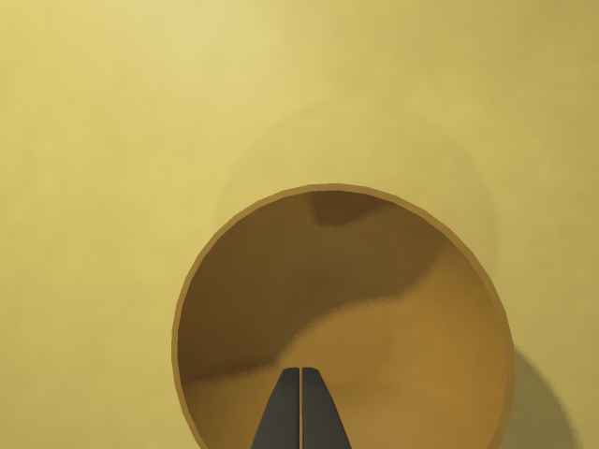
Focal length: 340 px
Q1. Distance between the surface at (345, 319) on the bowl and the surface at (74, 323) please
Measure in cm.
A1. 16.8

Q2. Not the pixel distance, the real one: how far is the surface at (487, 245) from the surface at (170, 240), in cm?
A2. 17.2

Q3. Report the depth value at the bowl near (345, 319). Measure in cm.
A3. 17.2

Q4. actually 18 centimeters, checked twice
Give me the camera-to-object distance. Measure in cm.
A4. 18

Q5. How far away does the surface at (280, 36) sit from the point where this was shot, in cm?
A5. 20.5

